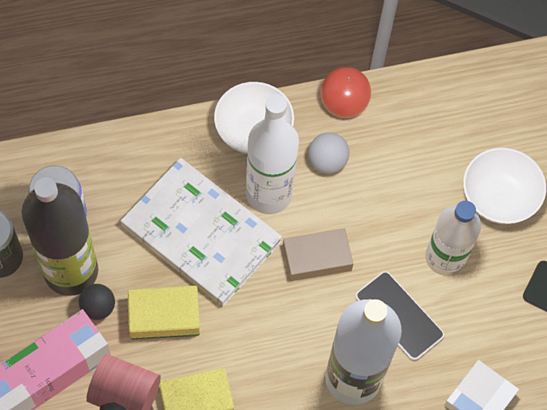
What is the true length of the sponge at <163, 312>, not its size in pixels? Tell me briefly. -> Roughly 0.11 meters.
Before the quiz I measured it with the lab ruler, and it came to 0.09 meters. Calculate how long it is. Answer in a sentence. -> It's 0.09 meters long.
